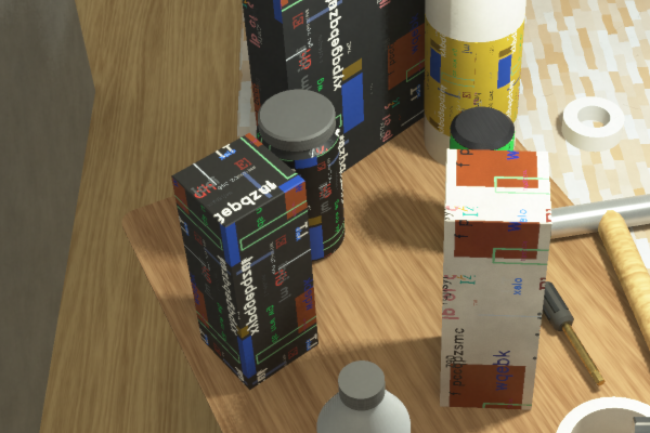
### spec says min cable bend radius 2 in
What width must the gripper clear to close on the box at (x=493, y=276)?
approx. 2.8 in

